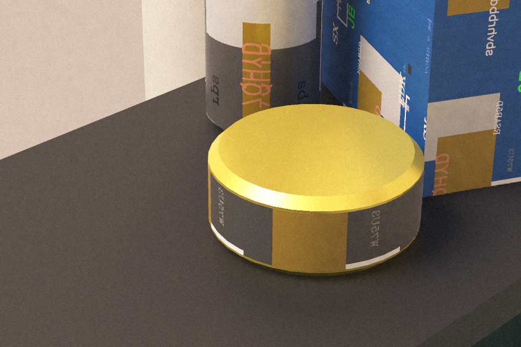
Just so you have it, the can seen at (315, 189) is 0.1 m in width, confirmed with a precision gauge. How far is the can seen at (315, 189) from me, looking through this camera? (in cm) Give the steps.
Actual size = 10.0 cm (given)
Endpoints: (208, 190), (422, 190)
Size in pixels = 422 − 208 = 214 px
Focal length ≈ 1380 px
Distance from the camera = focal length × actual size ÷ size in pixels = 1380 × 10.0 ÷ 214 = 64.5 cm
